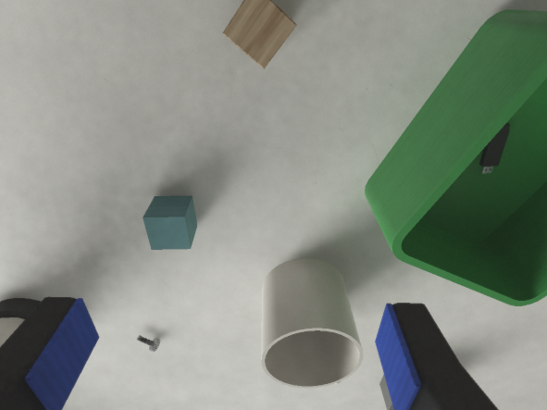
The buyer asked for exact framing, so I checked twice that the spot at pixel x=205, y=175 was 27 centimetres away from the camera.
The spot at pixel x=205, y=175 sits 27 centimetres from the camera.
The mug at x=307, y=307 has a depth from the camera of 26.9 centimetres.
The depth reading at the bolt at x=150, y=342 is 37.3 centimetres.
